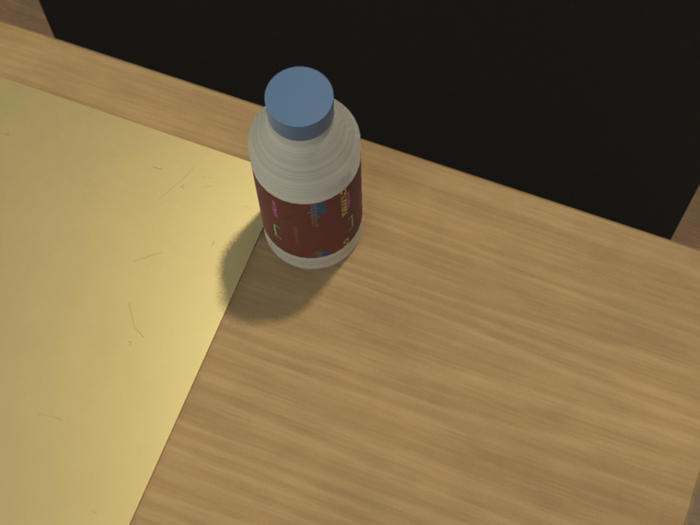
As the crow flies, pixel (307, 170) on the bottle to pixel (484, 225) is 14 centimetres.
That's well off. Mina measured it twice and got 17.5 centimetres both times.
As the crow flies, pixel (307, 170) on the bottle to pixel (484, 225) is 17.5 centimetres.
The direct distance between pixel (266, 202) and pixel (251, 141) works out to 4.6 centimetres.
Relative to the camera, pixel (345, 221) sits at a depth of 79.7 centimetres.
